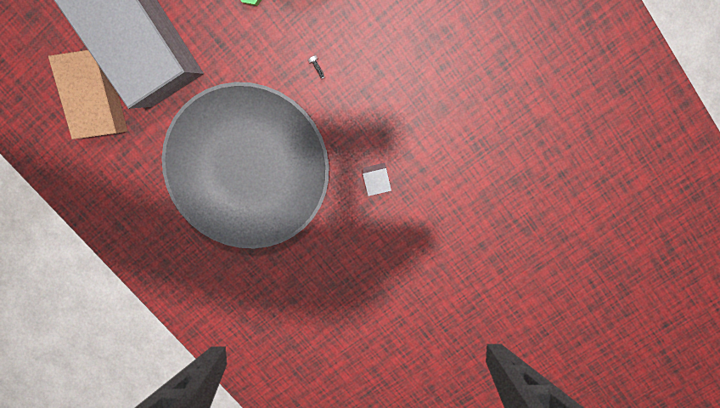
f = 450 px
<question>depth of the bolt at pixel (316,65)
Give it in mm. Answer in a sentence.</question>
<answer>The camera sees the bolt at pixel (316,65) at a depth of 396 millimeters.</answer>
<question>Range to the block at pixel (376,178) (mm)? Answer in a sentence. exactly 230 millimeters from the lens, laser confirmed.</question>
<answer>Seen from the camera, the block at pixel (376,178) lies at a depth of 230 millimeters.</answer>
